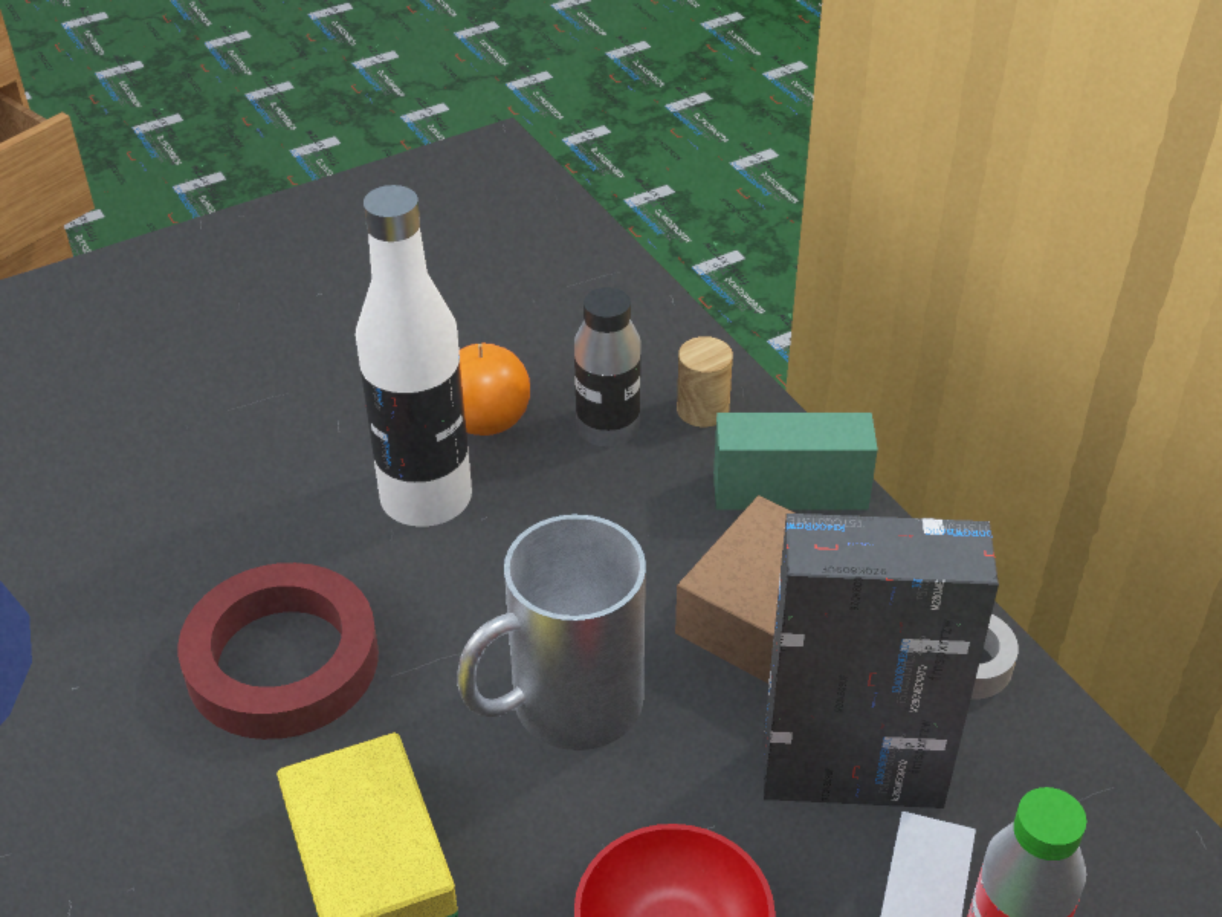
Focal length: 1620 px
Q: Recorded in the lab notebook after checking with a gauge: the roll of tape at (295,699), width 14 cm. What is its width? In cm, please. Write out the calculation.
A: Actual size ≈ 14.0 cm (from the question)
So the width is 14.0 cm.
